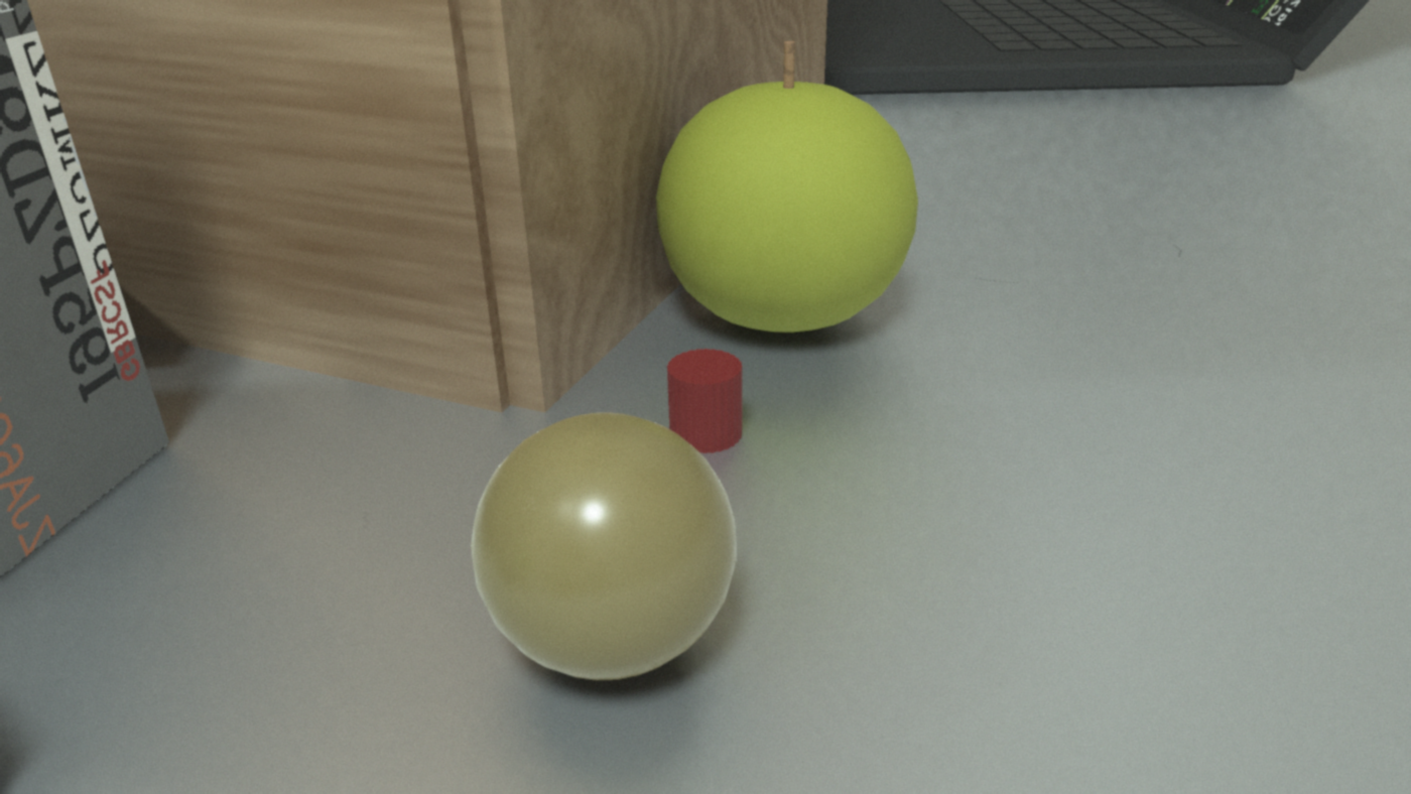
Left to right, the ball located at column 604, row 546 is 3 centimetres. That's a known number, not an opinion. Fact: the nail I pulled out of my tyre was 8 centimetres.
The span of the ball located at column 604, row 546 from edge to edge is 3 centimetres.
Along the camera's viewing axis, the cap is 17 centimetres out.
